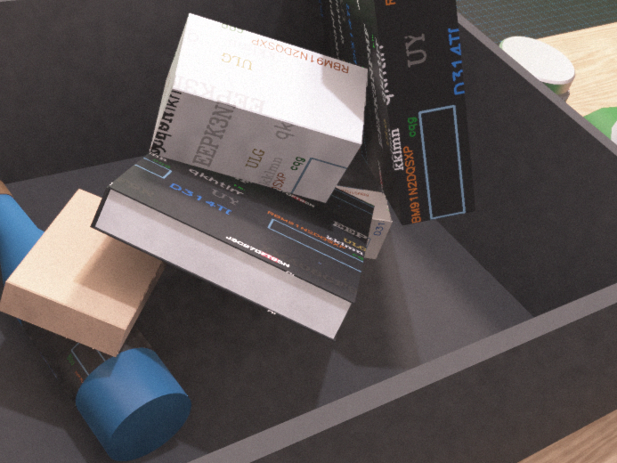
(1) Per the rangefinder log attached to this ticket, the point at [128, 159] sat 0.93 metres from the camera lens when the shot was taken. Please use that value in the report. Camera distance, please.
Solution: I'll go with the given 0.93 metres.
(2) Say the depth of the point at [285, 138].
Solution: 0.715 metres from the camera.
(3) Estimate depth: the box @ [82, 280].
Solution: That's 0.68 metres.
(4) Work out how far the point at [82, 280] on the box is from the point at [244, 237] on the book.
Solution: I get 0.104 metres.
